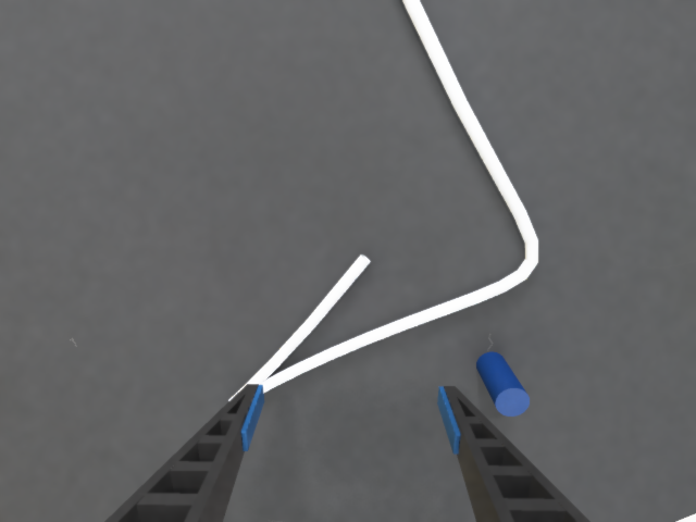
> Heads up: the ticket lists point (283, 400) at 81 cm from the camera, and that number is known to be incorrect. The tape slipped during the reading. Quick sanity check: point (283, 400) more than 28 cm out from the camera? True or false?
false
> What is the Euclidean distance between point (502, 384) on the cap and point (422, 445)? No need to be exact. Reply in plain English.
Around 7 cm.
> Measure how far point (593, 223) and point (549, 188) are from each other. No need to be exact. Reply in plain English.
Just about 3 cm.
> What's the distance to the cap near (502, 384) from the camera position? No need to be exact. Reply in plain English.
Close to 16 cm.
